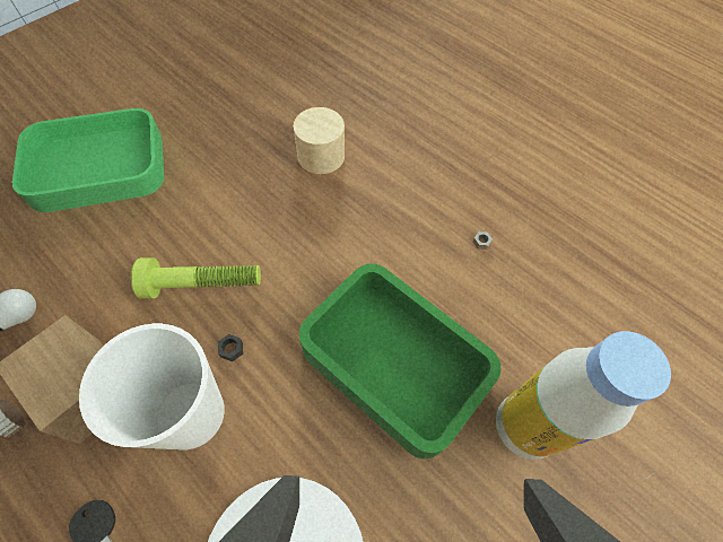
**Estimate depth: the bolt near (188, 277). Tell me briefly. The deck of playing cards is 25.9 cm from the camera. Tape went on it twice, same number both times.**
I'd estimate 34.5 cm.

